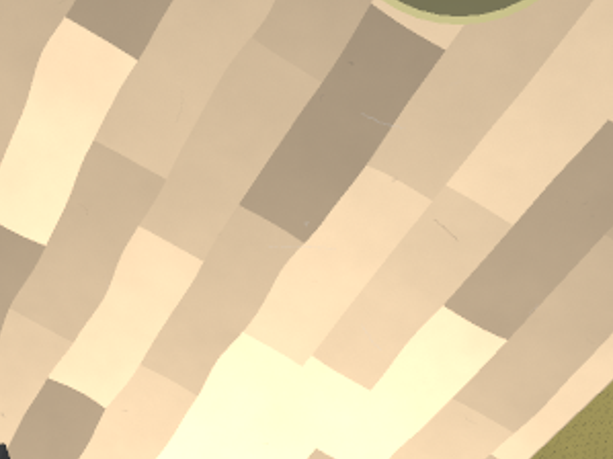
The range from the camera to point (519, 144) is 0.452 m.
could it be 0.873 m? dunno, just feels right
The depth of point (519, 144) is 0.452 m.
